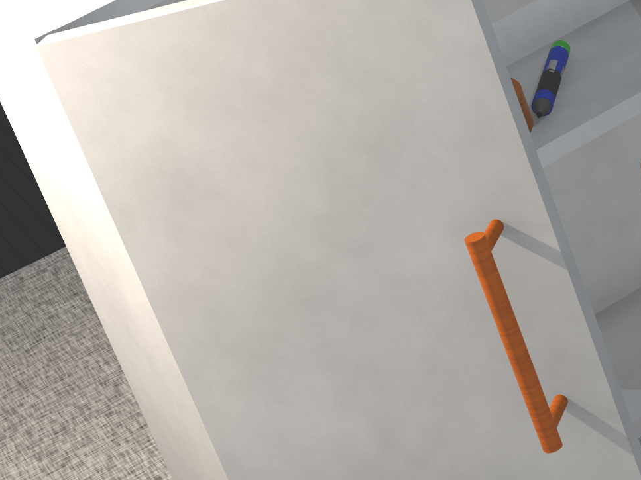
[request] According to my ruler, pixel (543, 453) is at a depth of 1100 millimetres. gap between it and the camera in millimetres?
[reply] No need to estimate: it's 1100 millimetres.
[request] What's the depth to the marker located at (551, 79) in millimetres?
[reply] The depth is 1303 millimetres.
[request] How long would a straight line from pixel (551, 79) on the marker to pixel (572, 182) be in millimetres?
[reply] 145 millimetres
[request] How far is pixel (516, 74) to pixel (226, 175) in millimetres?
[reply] 346 millimetres
